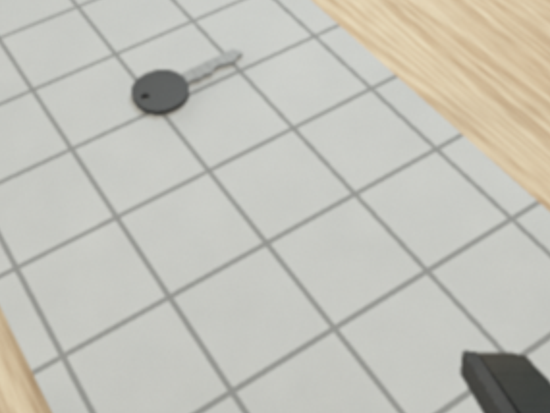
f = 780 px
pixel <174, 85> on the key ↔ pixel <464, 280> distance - 152 mm
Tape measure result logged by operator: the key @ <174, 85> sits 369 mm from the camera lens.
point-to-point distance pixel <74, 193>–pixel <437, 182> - 157 mm
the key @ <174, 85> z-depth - 369 mm
